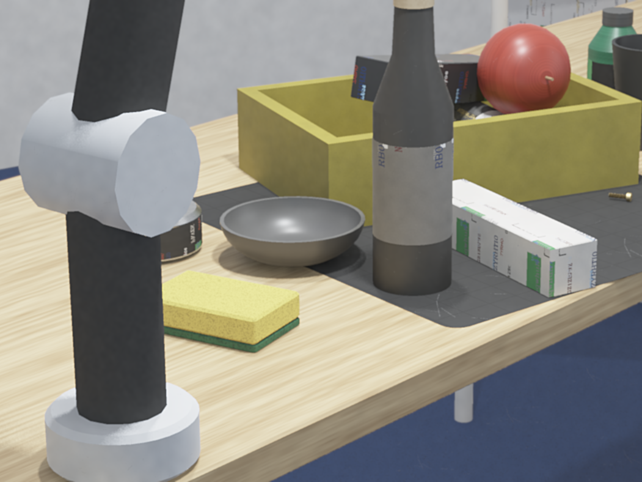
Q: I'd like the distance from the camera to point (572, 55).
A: ~83.3 in
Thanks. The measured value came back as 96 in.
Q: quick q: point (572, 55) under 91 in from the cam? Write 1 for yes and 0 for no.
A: 0
